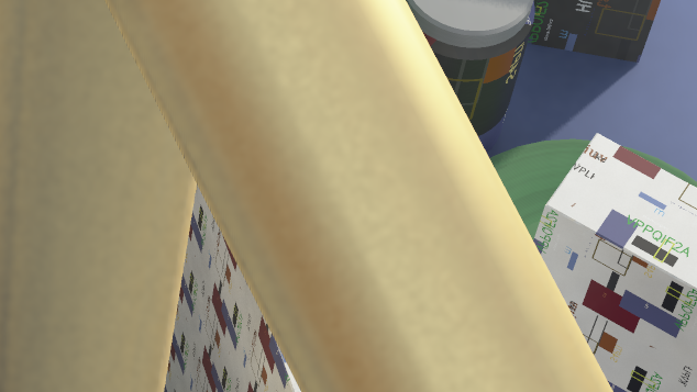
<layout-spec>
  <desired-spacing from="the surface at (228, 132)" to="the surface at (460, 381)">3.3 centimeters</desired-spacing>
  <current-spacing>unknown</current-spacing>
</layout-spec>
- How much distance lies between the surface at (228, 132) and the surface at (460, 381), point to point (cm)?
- Somewhere around 9.2 centimeters.
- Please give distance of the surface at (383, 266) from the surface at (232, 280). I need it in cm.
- I'd say 53.7 centimeters.
